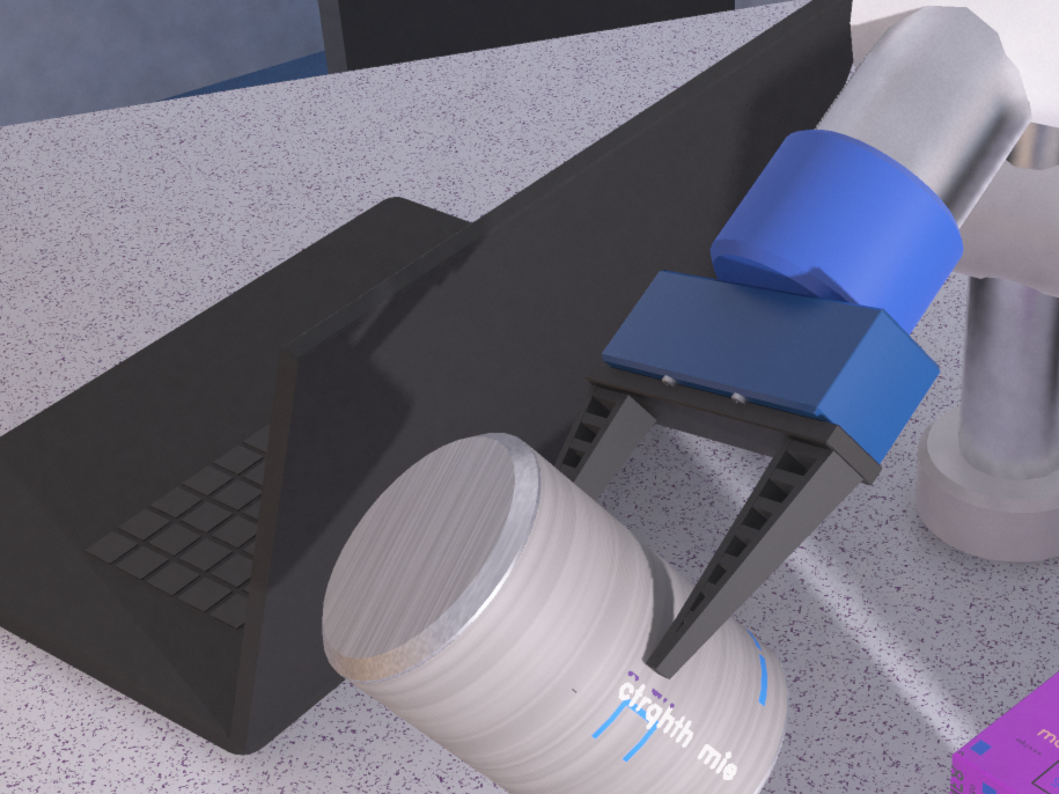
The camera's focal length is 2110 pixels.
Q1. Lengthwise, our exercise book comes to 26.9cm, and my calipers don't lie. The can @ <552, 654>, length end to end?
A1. 12.6cm

